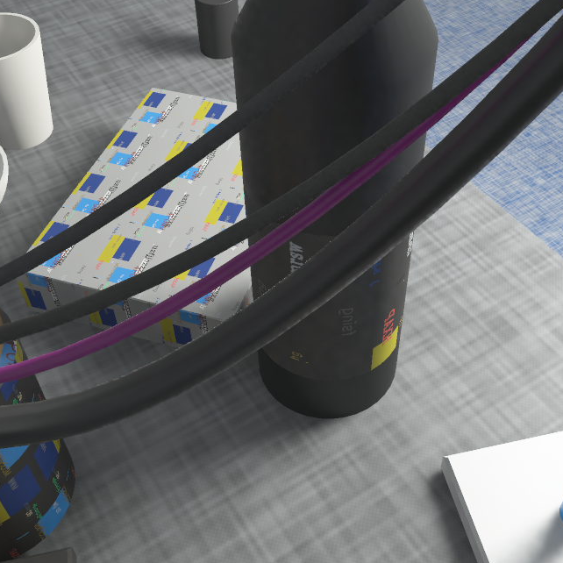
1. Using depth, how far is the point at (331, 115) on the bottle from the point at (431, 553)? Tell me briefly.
Around 10 inches, point to point.
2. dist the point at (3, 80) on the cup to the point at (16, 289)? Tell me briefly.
I'd say 7 inches.
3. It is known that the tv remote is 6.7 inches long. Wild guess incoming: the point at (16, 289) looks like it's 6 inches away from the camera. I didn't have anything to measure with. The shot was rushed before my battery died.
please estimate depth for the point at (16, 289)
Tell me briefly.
That's 22 inches.
